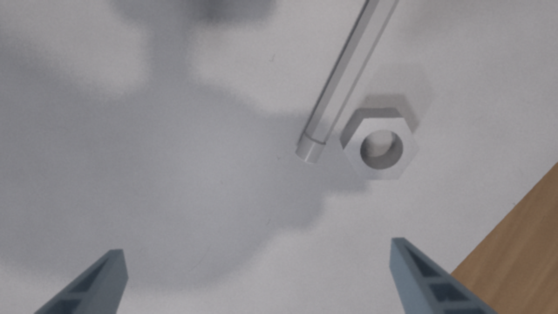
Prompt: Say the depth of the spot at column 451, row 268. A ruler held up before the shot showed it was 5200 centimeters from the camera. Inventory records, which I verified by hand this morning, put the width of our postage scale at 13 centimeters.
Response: That 5200 centimeters doesn't fit this picture. I'd estimate 21.4 centimeters.

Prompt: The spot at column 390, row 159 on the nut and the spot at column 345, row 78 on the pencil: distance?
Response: 3.9 centimeters

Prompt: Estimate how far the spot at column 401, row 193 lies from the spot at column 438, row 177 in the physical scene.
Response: 1.7 centimeters

